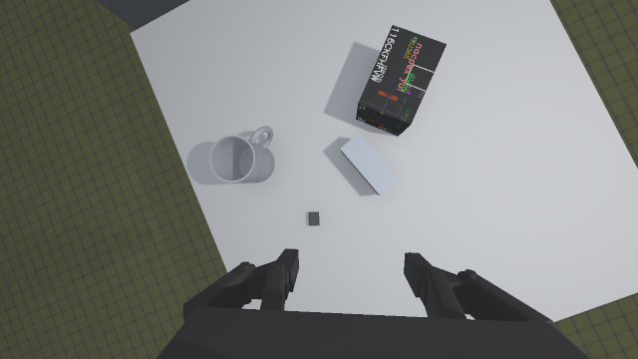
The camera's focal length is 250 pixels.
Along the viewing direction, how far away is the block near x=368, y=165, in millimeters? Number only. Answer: 424
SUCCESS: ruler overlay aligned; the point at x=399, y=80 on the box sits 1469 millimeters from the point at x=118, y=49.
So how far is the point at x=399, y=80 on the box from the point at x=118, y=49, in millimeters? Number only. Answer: 1469
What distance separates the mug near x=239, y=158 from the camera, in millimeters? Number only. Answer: 502
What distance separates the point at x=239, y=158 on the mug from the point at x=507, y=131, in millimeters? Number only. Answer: 498
